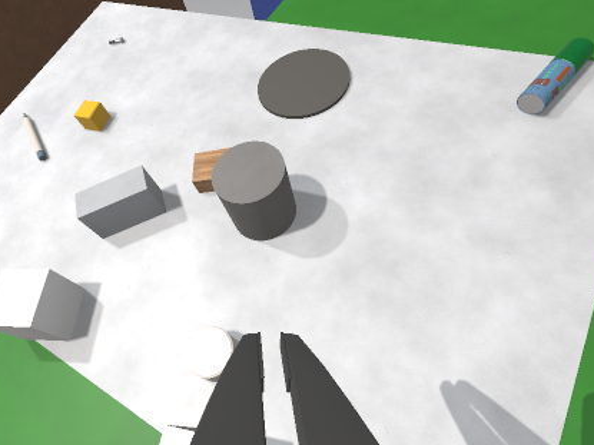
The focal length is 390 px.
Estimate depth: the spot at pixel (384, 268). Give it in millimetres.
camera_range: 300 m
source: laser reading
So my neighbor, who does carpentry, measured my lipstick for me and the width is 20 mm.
Roughly 304 mm. The 300 m figure must have the wrong number or unit.
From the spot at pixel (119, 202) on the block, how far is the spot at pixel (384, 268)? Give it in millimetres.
about 225 mm
